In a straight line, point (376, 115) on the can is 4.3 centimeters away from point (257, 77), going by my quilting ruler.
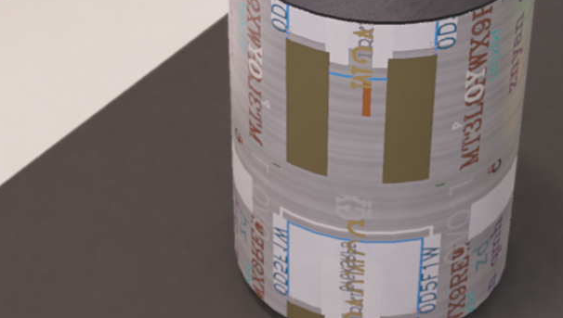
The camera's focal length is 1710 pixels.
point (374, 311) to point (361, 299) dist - 0.7 centimeters
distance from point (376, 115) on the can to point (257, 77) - 4.3 centimeters
